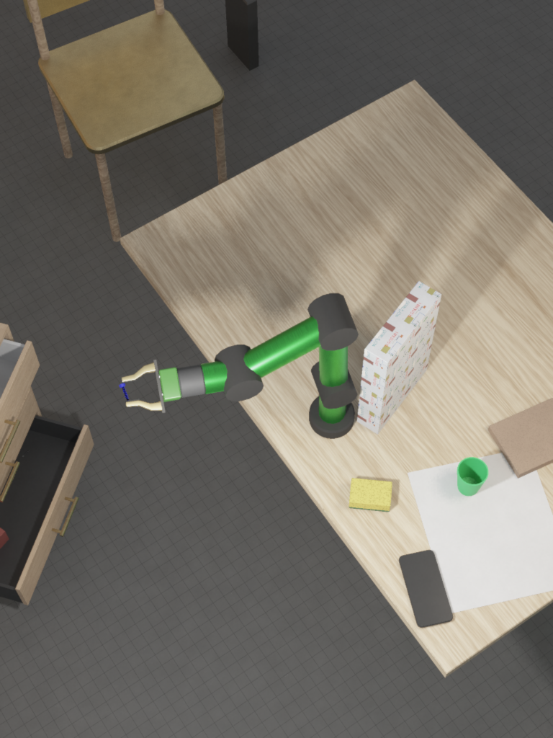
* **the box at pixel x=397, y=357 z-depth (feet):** 8.3
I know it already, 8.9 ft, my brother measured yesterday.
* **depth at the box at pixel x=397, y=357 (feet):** 8.9
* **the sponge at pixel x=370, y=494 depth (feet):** 9.3
